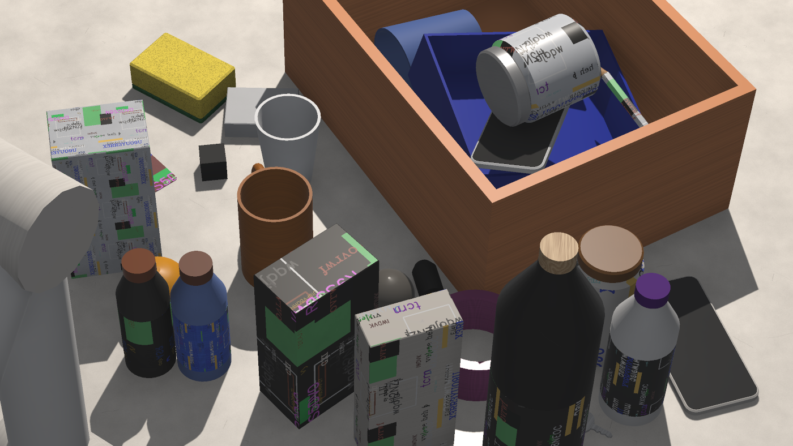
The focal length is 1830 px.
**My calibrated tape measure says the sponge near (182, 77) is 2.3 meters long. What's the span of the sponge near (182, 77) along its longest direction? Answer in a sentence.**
Roughly 0.1 meters. The 2.3 meters figure must have the wrong number or unit.

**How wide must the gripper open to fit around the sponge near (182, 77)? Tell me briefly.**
0.07 meters wide.

